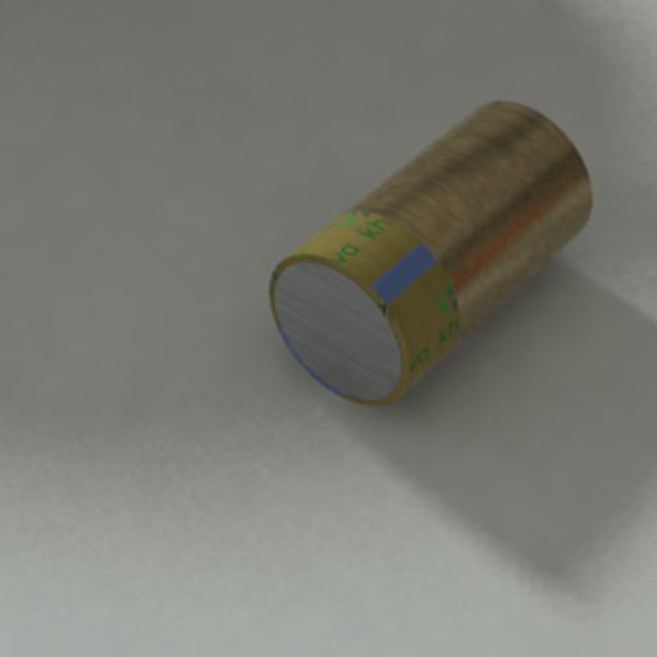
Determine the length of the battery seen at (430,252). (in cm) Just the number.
6.8
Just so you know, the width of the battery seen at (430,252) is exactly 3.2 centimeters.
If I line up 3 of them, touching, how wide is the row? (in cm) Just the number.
9.6
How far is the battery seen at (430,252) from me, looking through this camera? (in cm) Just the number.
33.1
